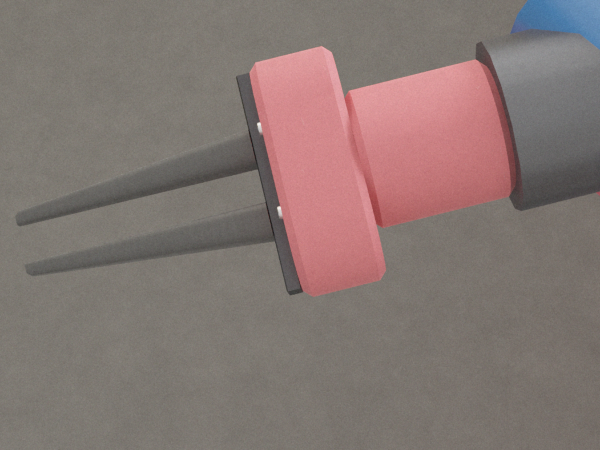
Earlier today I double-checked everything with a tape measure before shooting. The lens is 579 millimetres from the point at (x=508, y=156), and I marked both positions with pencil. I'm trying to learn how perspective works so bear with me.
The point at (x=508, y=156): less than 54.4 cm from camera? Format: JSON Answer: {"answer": false}
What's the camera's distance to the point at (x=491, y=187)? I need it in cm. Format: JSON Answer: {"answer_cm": 58.9}
